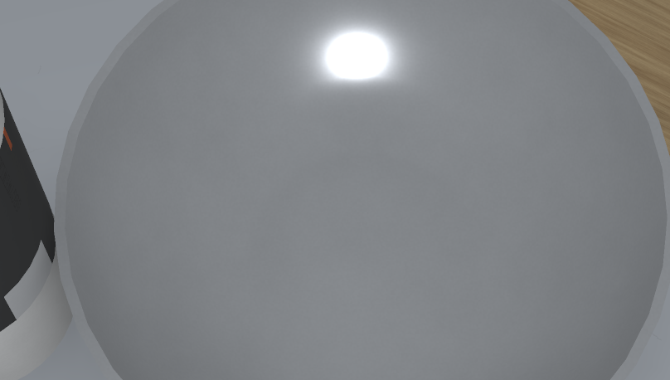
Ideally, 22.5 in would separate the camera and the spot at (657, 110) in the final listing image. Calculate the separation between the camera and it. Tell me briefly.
Looks like 22.3 in.
